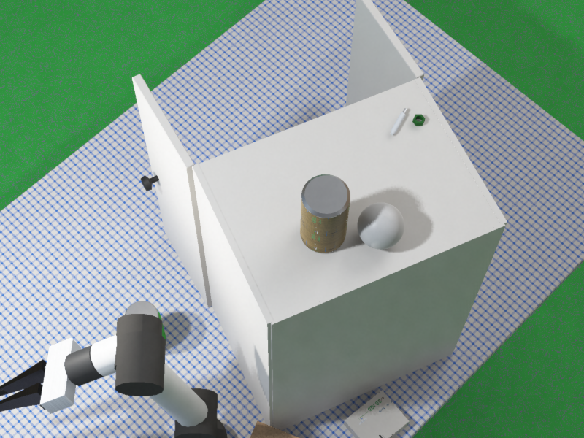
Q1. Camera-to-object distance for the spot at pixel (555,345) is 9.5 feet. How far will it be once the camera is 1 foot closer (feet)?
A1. 8.5 feet

